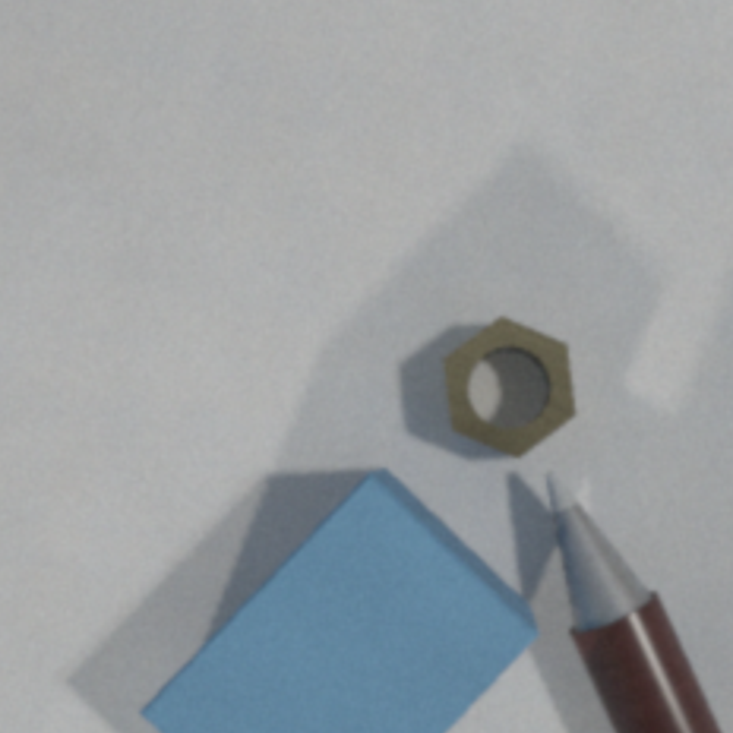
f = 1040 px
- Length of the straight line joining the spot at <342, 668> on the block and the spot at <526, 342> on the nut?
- 5.5cm
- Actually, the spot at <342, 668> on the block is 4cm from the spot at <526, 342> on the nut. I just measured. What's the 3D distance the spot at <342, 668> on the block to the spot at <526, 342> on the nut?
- 4cm
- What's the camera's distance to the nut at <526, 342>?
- 11.5cm
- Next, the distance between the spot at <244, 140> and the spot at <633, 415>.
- 5.6cm
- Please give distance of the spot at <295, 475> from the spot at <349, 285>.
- 2.3cm
